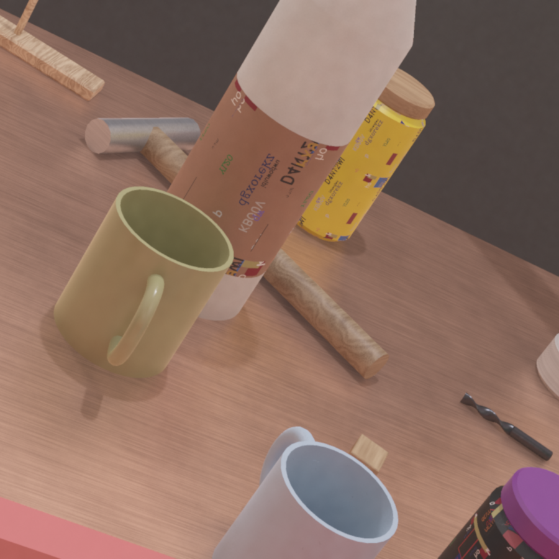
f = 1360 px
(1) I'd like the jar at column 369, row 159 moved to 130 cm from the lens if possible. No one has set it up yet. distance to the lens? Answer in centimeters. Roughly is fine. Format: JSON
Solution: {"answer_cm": 110}
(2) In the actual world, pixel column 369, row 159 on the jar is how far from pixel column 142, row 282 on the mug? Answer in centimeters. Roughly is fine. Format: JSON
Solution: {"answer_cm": 35}
